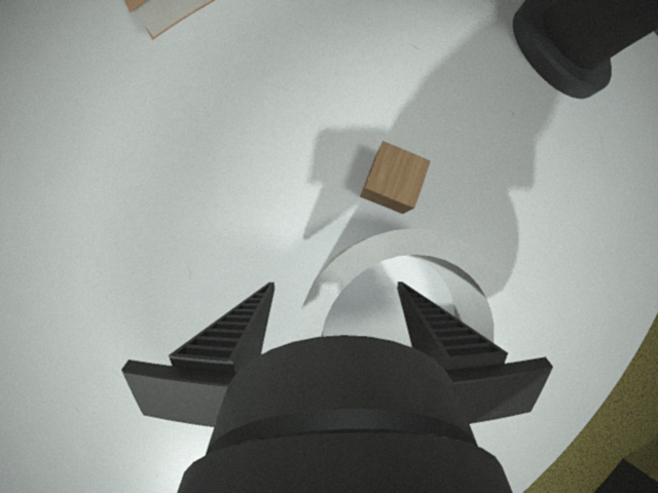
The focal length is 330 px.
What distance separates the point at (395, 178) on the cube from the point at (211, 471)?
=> 13.9 centimetres
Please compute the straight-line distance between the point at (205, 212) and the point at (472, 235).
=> 15.3 centimetres
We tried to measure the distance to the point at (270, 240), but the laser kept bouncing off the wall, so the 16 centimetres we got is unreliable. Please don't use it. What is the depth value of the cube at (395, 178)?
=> 15 centimetres
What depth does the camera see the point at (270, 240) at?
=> 17.5 centimetres
